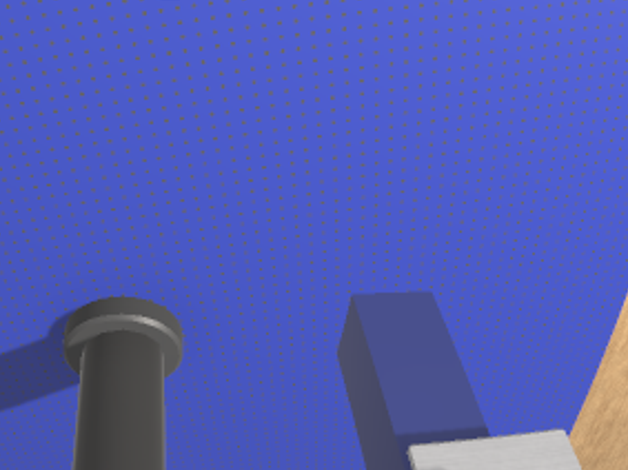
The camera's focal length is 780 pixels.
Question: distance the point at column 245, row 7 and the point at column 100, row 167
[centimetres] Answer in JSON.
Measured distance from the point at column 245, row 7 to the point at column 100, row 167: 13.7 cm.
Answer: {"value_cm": 13.7}

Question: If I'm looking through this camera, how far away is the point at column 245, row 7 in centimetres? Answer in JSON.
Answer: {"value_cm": 40.6}

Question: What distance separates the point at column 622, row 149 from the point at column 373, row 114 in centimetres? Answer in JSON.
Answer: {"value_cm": 19.3}

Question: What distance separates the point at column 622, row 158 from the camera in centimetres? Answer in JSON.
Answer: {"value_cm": 53.1}

